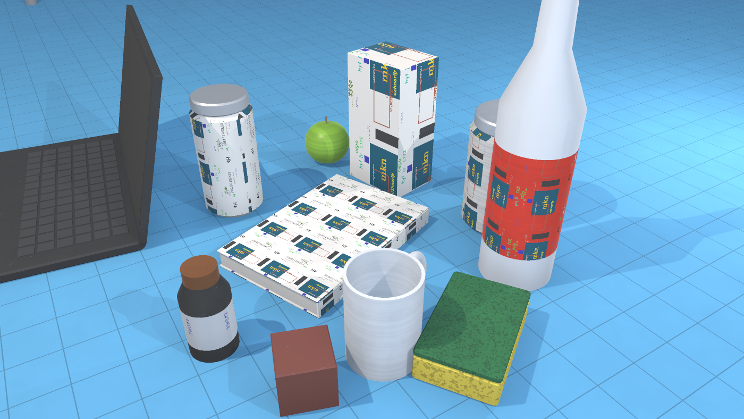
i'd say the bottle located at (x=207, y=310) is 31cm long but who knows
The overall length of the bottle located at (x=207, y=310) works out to 9.6cm.
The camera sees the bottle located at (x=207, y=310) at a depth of 46.9cm.
